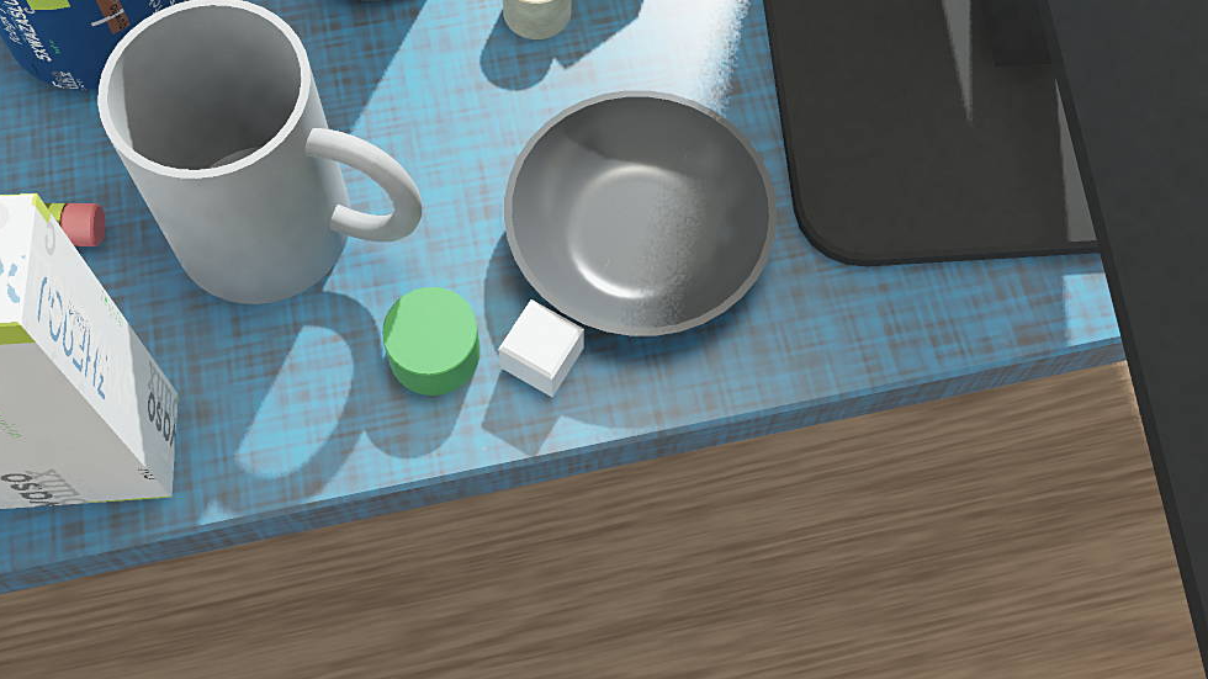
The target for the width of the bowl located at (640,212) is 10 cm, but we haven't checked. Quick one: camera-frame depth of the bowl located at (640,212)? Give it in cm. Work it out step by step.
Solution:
True size ≈ 10.3 cm
Opposite edges: (504, 213), (775, 213)
Size in pixels = 775 − 504 = 271 px
Focal length ≈ 1500 px
Depth = focal length × true size / size in pixels = 1500 × 10.3 / 271 = 57.0 cm
